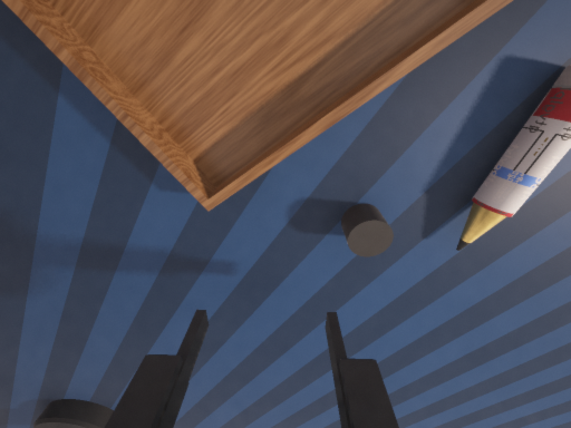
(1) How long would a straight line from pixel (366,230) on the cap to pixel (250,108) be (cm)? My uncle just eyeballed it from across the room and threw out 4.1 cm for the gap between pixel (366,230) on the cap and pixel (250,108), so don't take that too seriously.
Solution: 8.2 cm
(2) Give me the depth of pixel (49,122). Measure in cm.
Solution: 11.4 cm
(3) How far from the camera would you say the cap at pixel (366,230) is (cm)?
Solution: 11.7 cm
